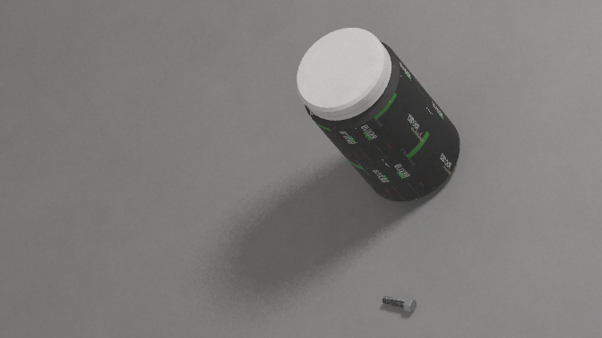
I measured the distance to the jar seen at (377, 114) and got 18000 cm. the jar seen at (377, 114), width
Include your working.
18000 cm can't be right, so I'll go by the picture.
Depth ≈ 318.8 cm
Edge pixels: (336, 147), (417, 81)
Size in pixels = √((417 − 336)² + (147 − 81)²) = 104 px
Focal length ≈ 4960 px
Actual size = depth × size in pixels ÷ focal length = 318.8 × 104 ÷ 4960 = 6.7 cm
